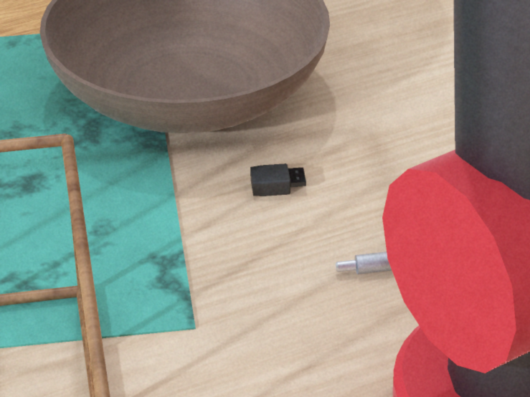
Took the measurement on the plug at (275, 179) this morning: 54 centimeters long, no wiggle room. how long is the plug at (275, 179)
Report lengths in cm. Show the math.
54 centimeters can't be right, so I'll go by the picture.
Depth ~ 104.4 cm
Endpoints: (251, 181), (305, 177)
Apparent span = sqrt((305 - 251)**2 + (181 - 177)**2) = 54 px
Focal length ~ 1900 px
True span = depth * apparent span / focal length = 104.4 * 54 / 1900 = 3.0 cm
